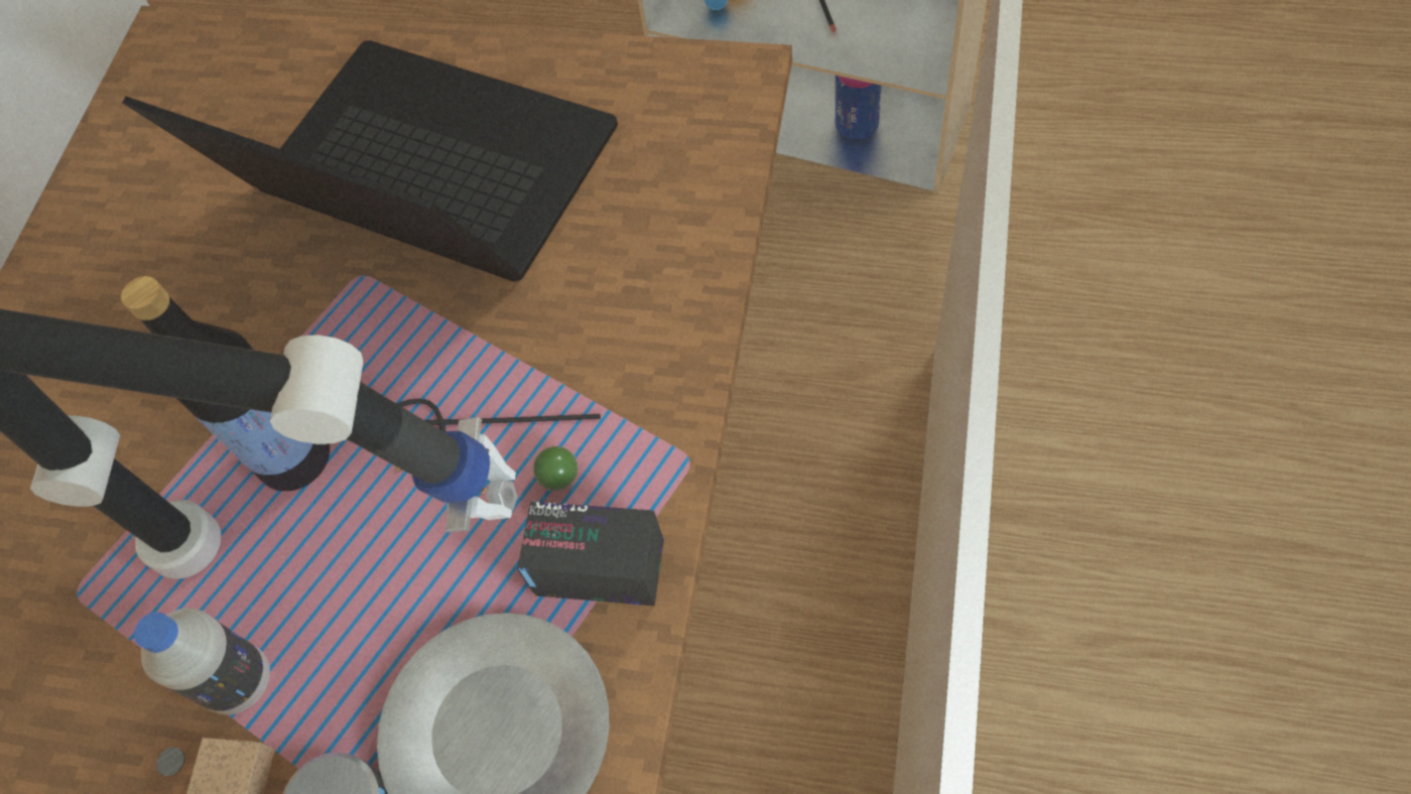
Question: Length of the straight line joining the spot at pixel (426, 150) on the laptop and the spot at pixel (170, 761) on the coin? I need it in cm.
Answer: 69.1 cm

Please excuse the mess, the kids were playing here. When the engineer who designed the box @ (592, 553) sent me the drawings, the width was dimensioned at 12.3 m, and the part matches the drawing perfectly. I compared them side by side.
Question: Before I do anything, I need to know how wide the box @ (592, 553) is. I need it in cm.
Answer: I think there's been a mix-up: it looks like 12.3 cm, not 12.3 m.

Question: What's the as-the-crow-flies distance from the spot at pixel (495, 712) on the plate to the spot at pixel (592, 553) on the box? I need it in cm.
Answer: 16.7 cm

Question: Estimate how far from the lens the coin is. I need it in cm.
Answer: 104.5 cm

